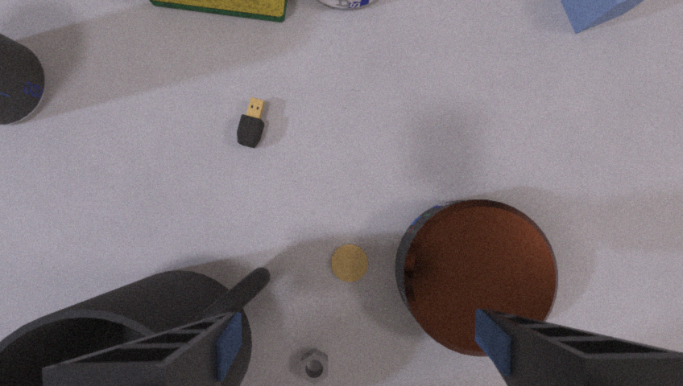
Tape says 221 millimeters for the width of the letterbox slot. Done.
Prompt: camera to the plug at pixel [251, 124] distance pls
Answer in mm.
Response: 208

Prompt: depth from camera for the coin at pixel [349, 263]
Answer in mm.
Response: 217

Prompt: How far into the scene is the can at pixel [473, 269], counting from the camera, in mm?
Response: 186

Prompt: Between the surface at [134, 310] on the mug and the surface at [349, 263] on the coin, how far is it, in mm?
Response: 117

